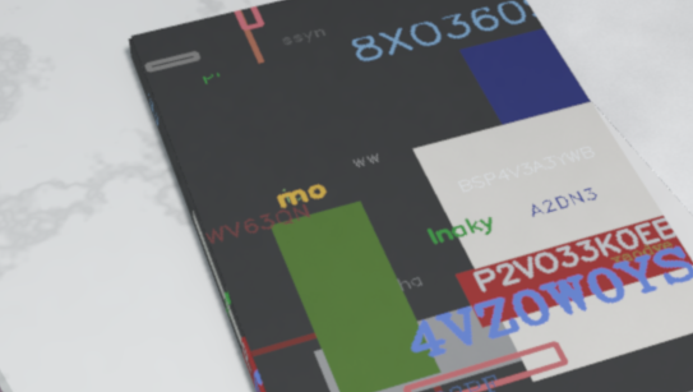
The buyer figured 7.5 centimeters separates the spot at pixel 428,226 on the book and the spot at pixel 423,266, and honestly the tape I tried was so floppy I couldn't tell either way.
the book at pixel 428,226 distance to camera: 46.6 centimeters
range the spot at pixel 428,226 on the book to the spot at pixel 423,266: 1.5 centimeters
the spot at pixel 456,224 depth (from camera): 46.6 centimeters
